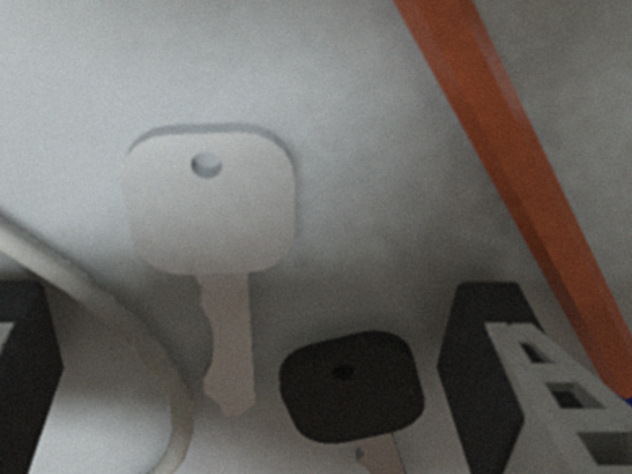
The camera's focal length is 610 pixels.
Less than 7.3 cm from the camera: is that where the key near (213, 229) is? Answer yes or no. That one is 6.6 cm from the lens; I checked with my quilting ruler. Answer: yes
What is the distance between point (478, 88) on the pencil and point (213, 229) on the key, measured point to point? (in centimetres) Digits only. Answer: 3.1
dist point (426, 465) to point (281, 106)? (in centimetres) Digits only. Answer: 6.6
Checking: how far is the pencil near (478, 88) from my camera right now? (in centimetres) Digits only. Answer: 5.5
